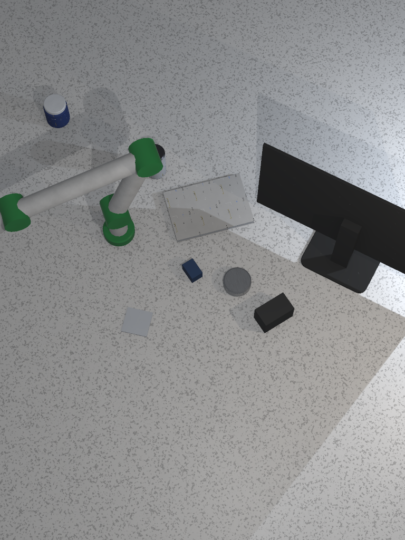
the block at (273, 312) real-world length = 0.12 m.
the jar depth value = 3.37 m.
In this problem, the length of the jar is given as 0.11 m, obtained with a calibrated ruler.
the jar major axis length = 0.11 m.
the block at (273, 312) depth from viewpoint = 3.13 m.
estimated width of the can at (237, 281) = 0.08 m.
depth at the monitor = 3.06 m.
